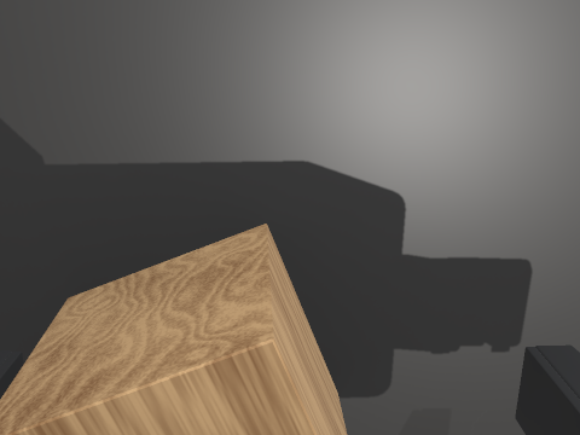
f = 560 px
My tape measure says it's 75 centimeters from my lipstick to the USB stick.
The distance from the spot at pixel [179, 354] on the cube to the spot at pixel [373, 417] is 8 centimeters.
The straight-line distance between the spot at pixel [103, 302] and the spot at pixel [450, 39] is 9 centimeters.
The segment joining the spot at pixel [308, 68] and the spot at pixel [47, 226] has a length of 7 centimeters.
